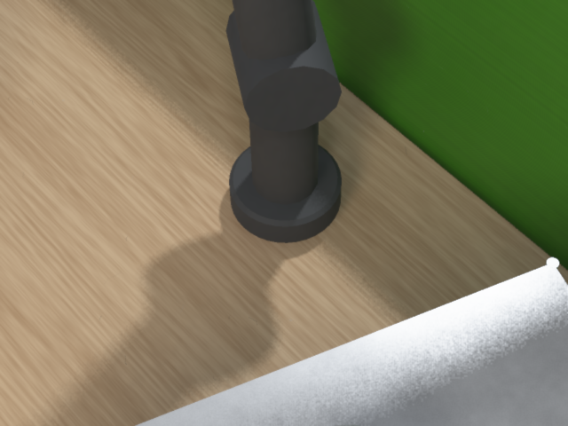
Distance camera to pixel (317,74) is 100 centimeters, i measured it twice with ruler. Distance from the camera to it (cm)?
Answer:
100 centimeters
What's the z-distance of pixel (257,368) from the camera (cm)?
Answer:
109.8 centimeters
